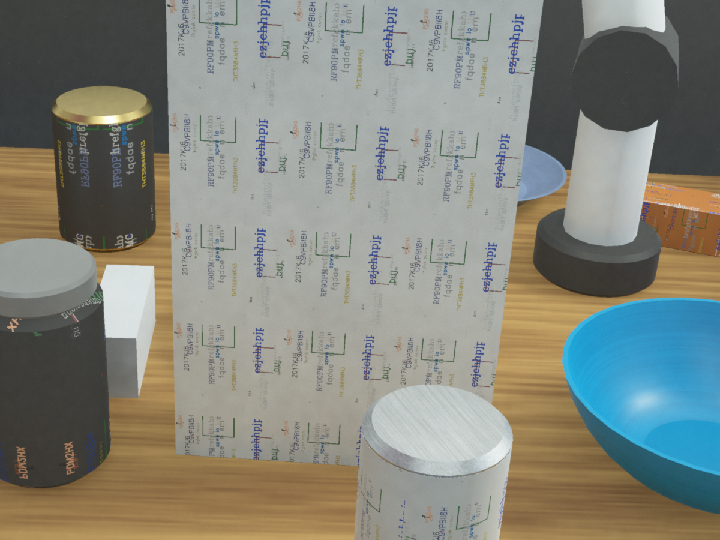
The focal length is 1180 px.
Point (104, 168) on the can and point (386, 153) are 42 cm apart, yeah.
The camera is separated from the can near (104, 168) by 107 cm.
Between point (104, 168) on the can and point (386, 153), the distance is 42 cm.
